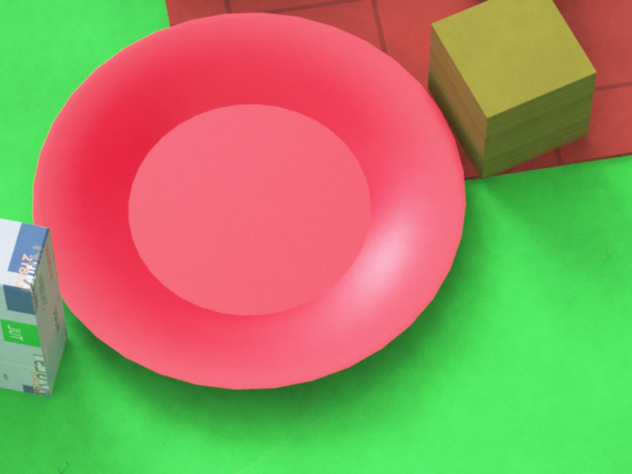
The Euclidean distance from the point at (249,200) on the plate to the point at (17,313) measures 130 mm.
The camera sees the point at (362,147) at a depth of 1209 mm.
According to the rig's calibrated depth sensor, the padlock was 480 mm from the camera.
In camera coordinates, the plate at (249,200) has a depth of 1200 mm.
